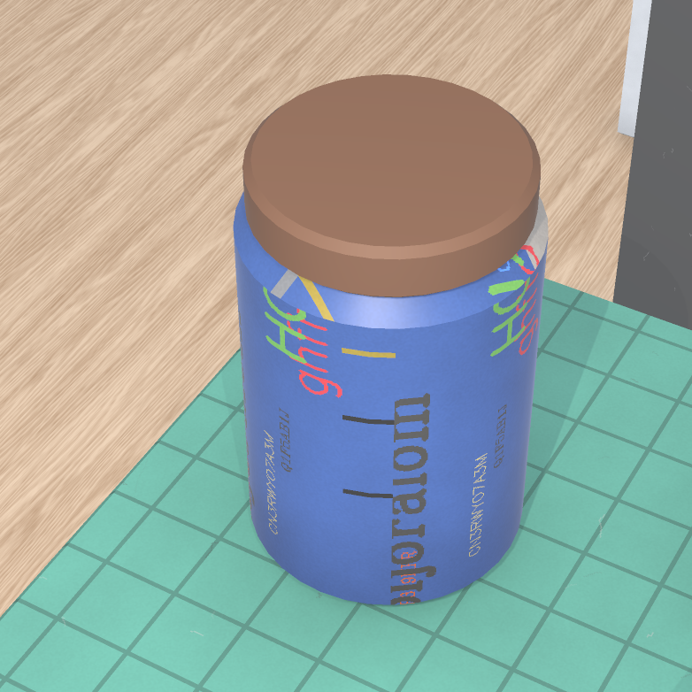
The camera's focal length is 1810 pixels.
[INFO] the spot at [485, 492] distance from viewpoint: 0.46 meters
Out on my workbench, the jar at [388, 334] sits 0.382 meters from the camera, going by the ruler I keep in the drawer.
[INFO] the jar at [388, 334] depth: 0.382 meters
